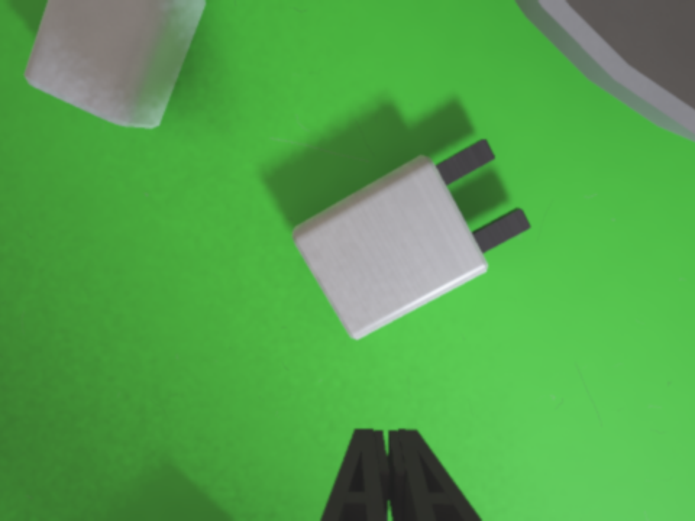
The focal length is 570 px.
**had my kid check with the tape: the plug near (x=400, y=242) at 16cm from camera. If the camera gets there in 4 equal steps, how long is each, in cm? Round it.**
4cm.

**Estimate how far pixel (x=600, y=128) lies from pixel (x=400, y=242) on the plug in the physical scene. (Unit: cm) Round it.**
7cm.

